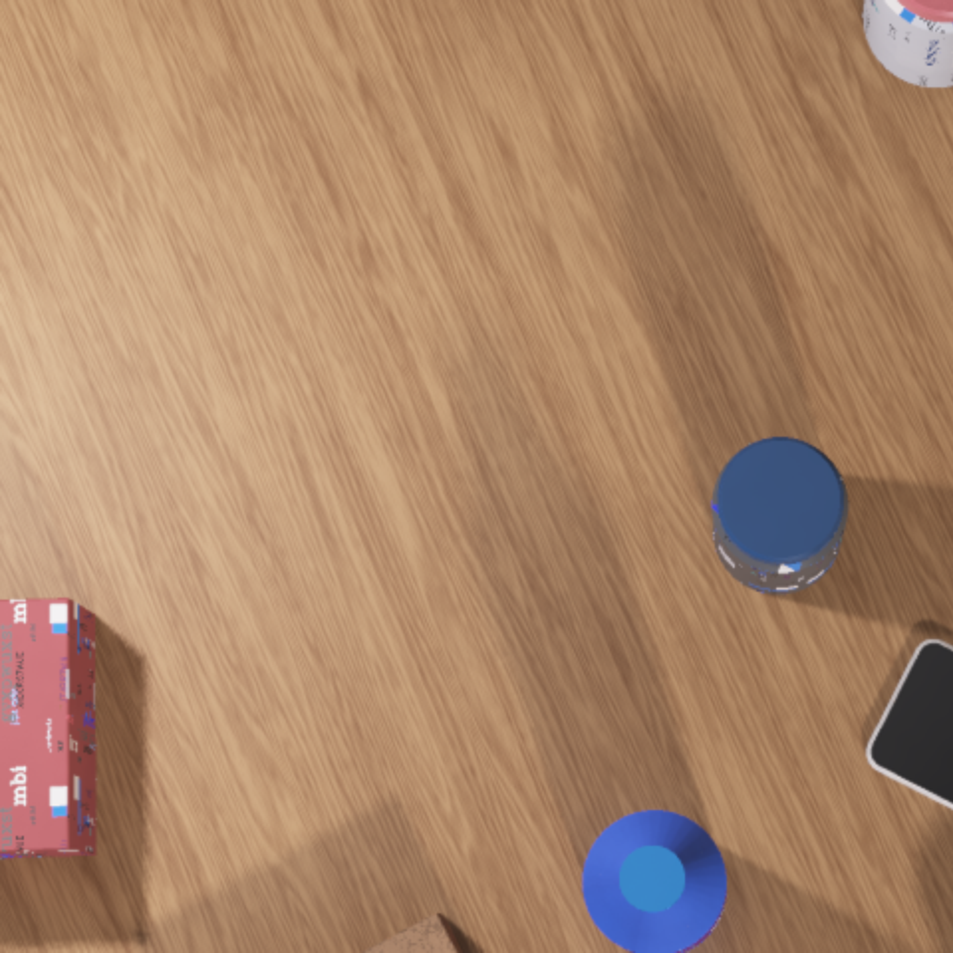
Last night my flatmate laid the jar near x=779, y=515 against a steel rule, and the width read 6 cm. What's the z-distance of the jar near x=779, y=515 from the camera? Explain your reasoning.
Physical span ≈ 6.0 cm (your figure)
Opposite edges: (713, 516), (846, 516)
Apparent span = 846 - 713 = 133 px
Focal length ≈ 3430 px
Distance from the camera = focal length · physical span / apparent span = 3430 · 6.0 / 133 = 154.7 cm
